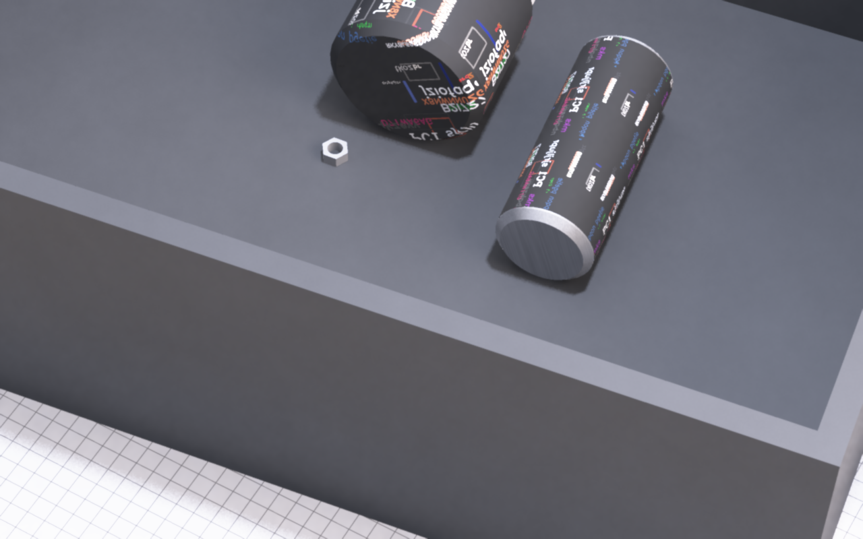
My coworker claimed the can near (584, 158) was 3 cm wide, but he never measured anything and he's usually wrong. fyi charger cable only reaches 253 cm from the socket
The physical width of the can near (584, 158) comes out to 5 cm.
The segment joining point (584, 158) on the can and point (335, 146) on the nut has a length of 15 cm.
